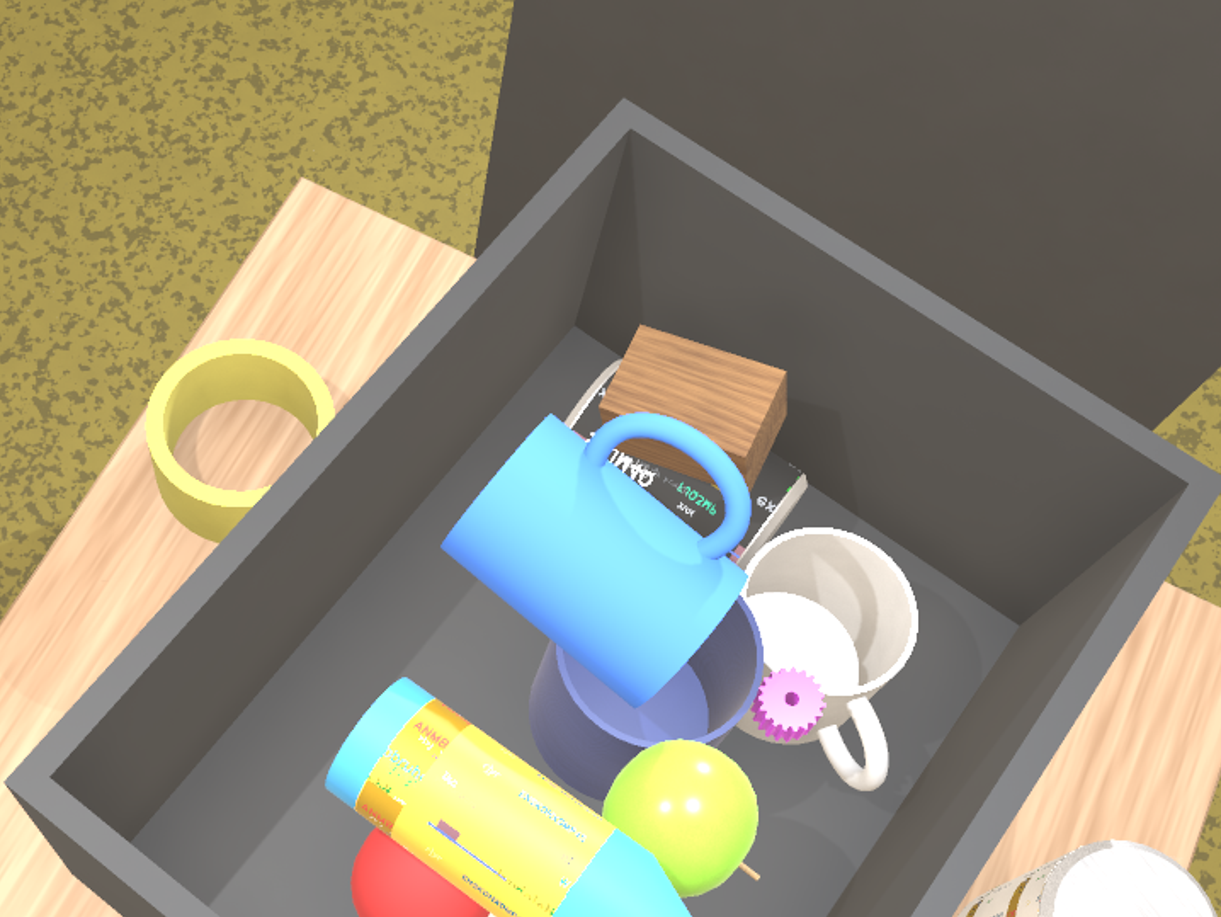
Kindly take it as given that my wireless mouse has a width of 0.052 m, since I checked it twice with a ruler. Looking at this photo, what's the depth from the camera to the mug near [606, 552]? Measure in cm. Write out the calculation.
Physical span ≈ 10.3 cm
Opposite edges: (520, 447), (723, 616)
Span in pixels = √((723 - 520)² + (616 - 447)²) = 264 px
Focal length ≈ 1570 px
Depth = focal length · physical span / span in pixels = 1570 · 10.3 / 264 = 61.3 cm
